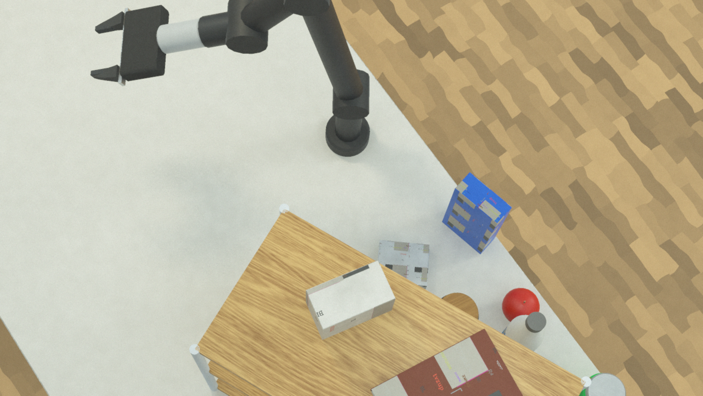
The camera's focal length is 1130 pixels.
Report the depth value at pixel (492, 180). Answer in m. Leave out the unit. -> 2.75
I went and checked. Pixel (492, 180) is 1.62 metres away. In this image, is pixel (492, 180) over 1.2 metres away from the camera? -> yes
